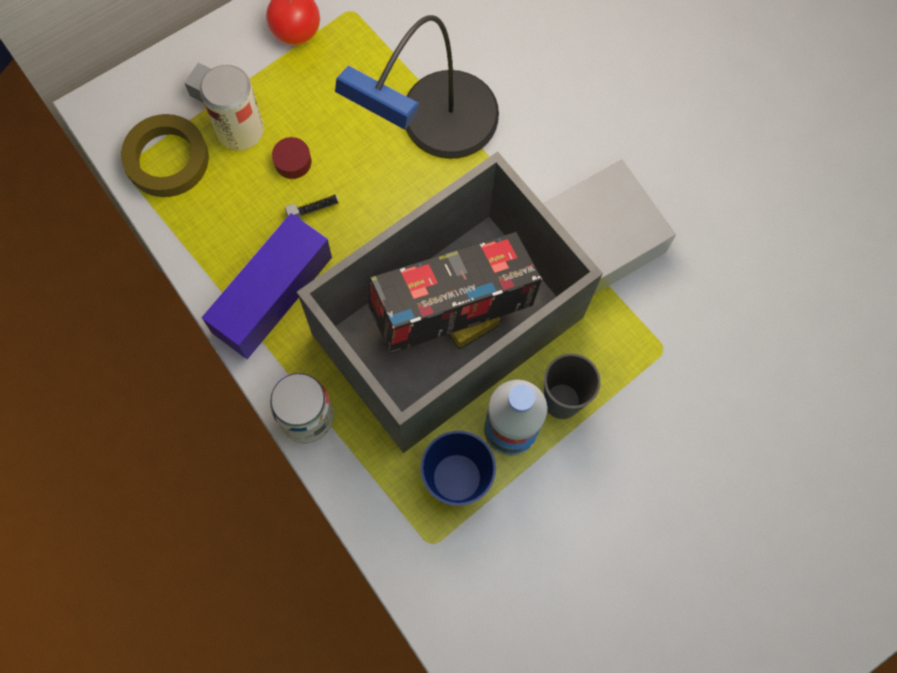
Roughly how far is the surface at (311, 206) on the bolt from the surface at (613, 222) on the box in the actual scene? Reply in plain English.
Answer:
0.4 m or so.
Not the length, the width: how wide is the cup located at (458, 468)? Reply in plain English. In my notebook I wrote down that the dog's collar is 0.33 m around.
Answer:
My estimate is 0.09 m.
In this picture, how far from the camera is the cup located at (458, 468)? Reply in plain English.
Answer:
Its depth is about 1.37 m.
